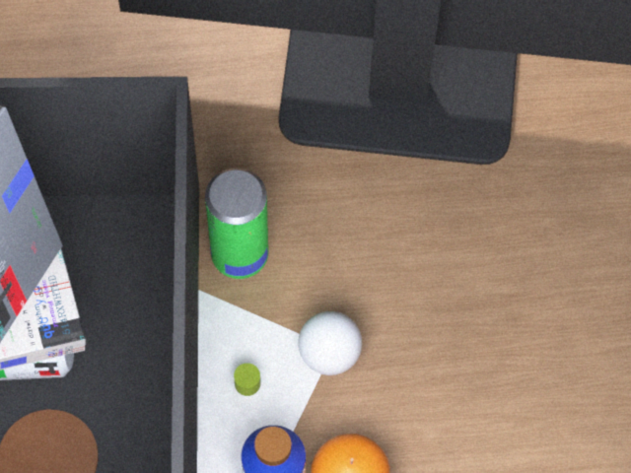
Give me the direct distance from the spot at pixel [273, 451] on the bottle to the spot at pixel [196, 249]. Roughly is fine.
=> 0.2 m
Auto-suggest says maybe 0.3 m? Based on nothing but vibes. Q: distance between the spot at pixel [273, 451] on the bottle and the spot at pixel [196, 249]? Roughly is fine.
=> 0.2 m
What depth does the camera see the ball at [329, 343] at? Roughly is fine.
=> 1.6 m
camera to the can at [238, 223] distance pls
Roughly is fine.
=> 1.6 m
